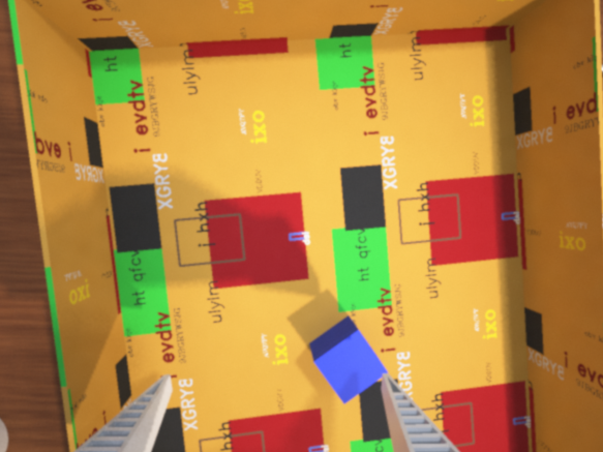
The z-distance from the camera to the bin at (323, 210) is 218 millimetres.
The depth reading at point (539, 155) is 203 millimetres.
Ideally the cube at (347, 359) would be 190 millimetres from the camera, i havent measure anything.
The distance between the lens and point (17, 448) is 217 millimetres.
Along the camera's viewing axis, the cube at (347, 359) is 195 millimetres out.
